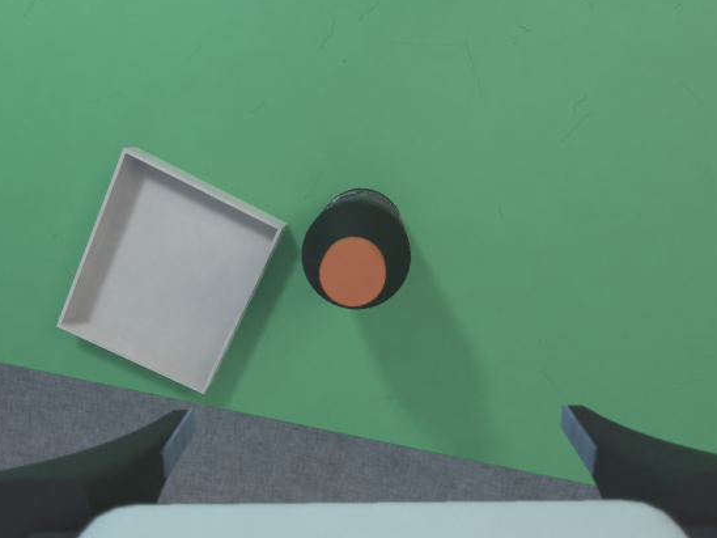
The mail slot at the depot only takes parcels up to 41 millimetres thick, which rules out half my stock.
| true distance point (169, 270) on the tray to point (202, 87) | 124 millimetres. |
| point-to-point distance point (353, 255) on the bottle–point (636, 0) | 248 millimetres. |
